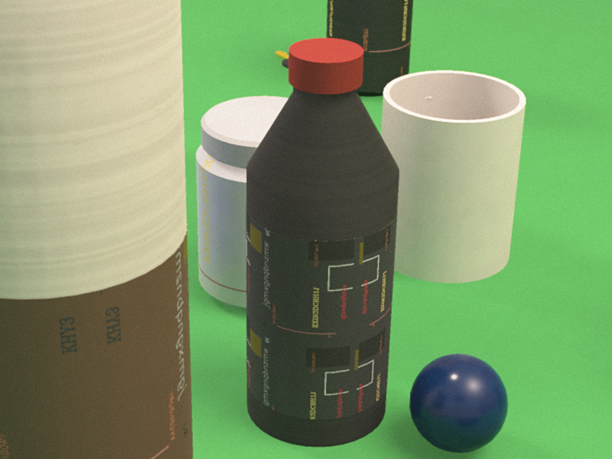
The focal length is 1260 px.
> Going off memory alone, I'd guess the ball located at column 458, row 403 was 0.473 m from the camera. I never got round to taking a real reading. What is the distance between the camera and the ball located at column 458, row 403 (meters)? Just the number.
0.528
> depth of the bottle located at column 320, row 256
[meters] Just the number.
0.51
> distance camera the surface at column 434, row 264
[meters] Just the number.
0.681
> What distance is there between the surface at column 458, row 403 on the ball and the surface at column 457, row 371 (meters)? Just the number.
0.014
